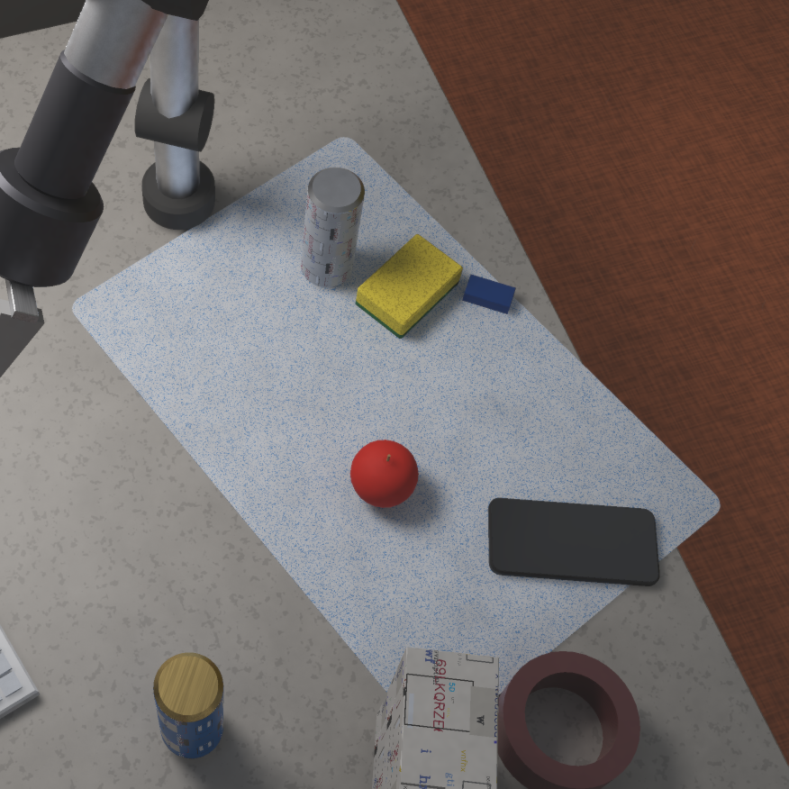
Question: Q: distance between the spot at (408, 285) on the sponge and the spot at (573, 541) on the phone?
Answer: about 29.4 centimeters

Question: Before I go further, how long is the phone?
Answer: about 15.2 centimeters

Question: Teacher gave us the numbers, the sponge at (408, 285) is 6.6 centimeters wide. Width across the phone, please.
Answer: about 7.3 centimeters

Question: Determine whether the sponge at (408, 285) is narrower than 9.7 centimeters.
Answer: yes

